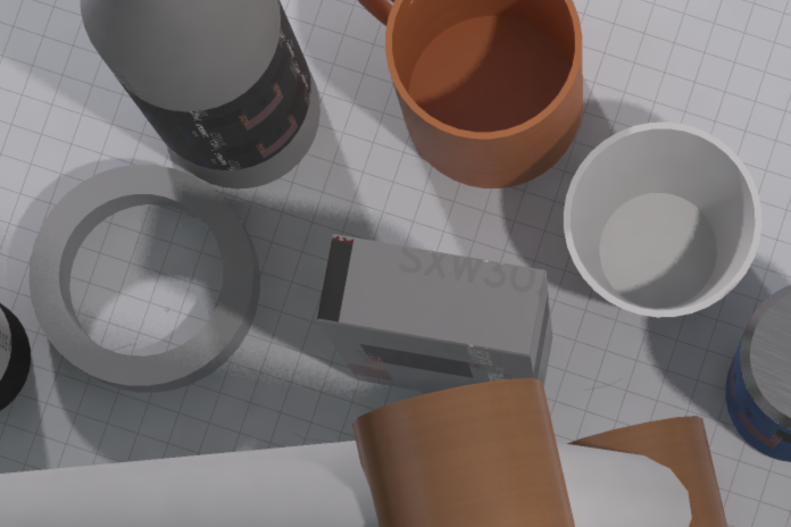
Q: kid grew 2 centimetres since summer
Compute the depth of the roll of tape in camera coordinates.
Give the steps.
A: Physical size ~ 10.3 cm
Edges: (55, 348), (233, 210)
Size in pixels = sqrt((233 - 55)**2 + (348 - 210)**2) = 225 px
Focal length ~ 2470 px
Distance = focal length * physical size / size in pixels = 2470 * 10.3 / 225 = 113.1 cm
